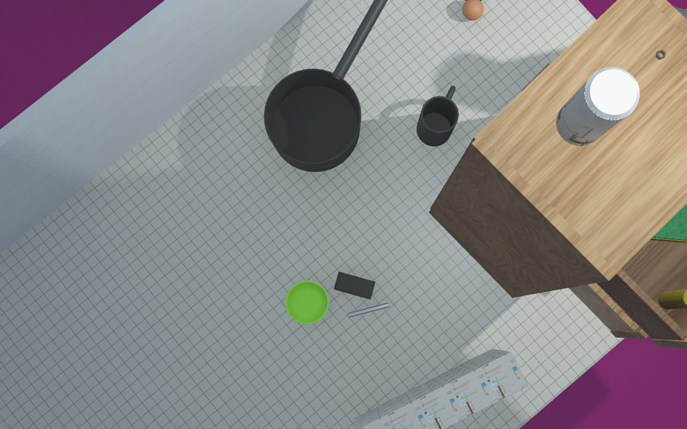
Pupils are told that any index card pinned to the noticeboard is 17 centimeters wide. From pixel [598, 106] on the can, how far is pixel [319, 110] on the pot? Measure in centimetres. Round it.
81 centimeters
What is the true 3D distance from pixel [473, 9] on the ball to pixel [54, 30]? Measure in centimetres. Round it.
153 centimeters
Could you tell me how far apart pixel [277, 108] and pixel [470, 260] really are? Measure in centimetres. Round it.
45 centimeters
